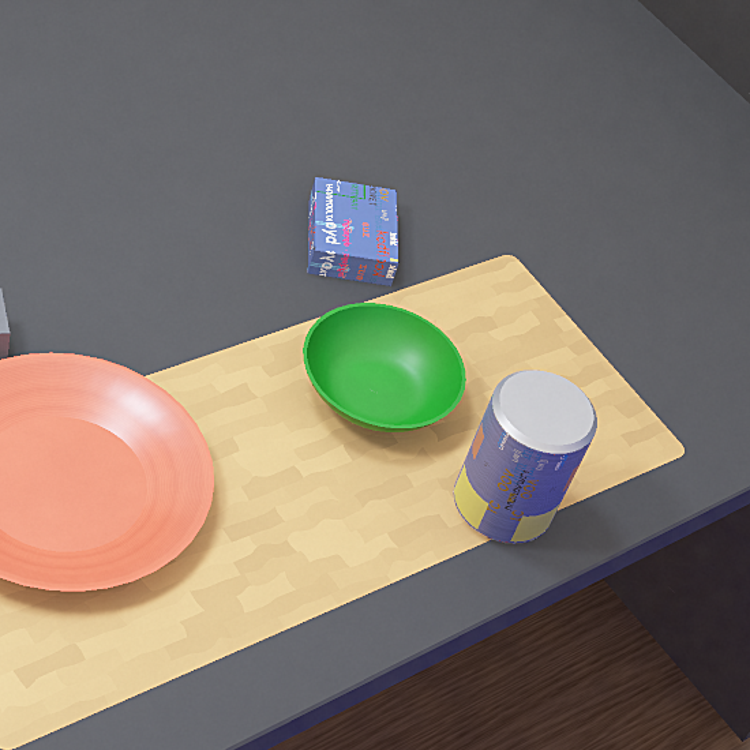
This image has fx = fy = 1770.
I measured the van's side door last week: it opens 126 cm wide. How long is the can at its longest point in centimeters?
12.5 cm

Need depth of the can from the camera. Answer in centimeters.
118 cm

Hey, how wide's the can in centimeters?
7.2 cm

